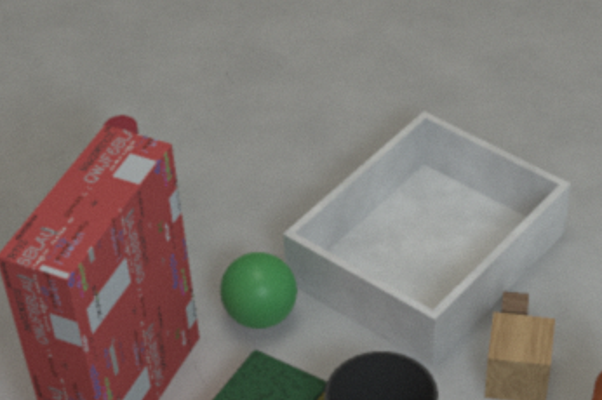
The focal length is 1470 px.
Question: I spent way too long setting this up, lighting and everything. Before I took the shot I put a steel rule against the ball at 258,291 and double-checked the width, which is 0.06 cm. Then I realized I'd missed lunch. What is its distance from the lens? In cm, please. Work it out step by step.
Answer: 0.06 cm can't be right, so I'll go by the picture.
Actual size ≈ 6.5 cm
Opposite edges: (231, 263), (285, 318)
Size in pixels = √((285 − 231)² + (318 − 263)²) = 77 px
Distance from the camera = focal length × actual size / size in pixels = 1470 × 6.5 / 77 = 124.1 cm
